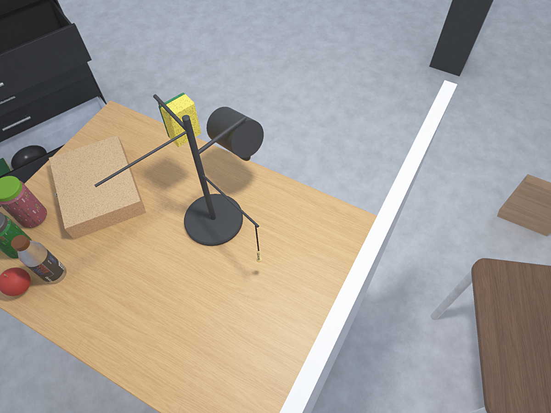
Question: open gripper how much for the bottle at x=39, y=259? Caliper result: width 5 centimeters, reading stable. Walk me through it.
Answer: Real span = 5.0 cm (your figure)
No estimate is needed, so the answer is 5.0 cm.
